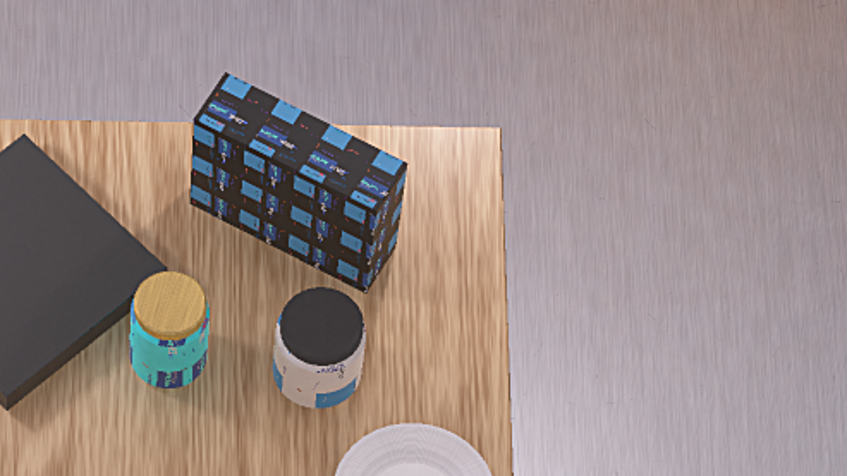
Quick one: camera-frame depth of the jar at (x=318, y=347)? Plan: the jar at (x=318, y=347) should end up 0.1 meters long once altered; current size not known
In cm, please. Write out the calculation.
Real size: about 11.7 cm
Opposite edges: (314, 408), (324, 288)
Size in pixels = sqrt((324 - 314)^2 + (408 - 288)^2) = 120 px
Focal length: about 4030 px
Distance from the camera = focal length * real size / size in pixels = 4030 * 11.7 / 120 = 392.9 cm
